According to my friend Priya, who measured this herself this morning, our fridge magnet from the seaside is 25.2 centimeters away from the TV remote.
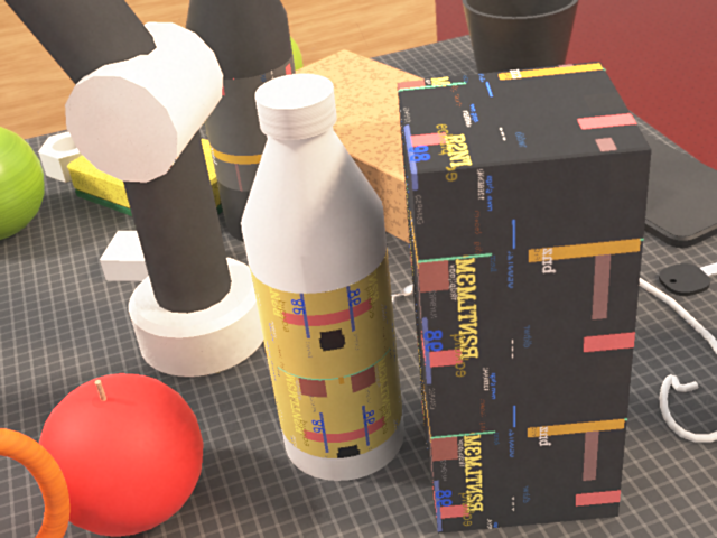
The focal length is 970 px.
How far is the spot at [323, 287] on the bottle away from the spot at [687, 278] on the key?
25.5 centimeters
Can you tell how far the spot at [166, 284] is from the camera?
50.5 centimeters
